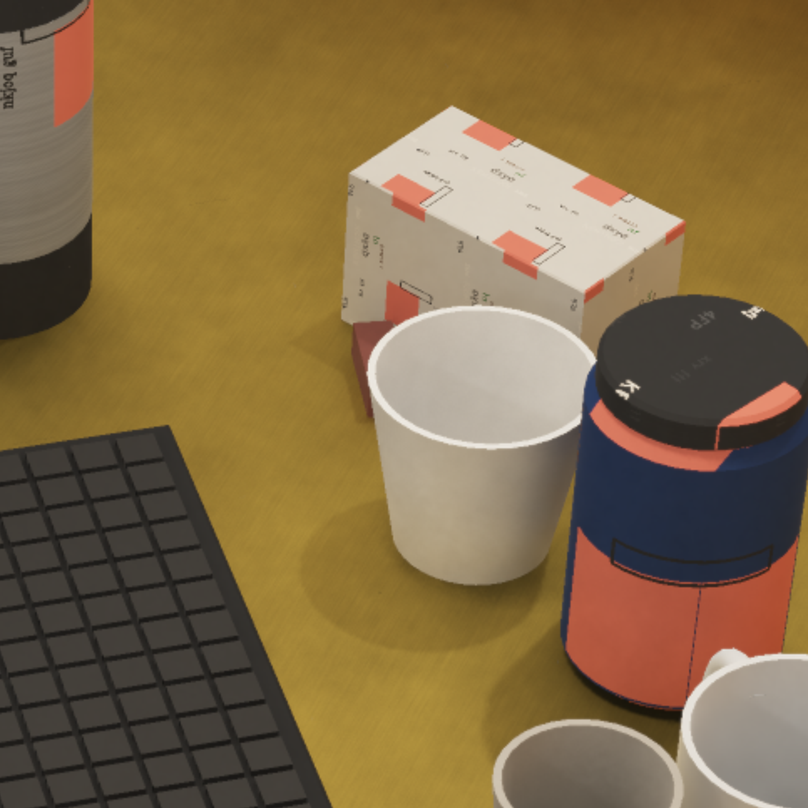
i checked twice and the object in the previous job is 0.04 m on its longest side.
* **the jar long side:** 0.16 m
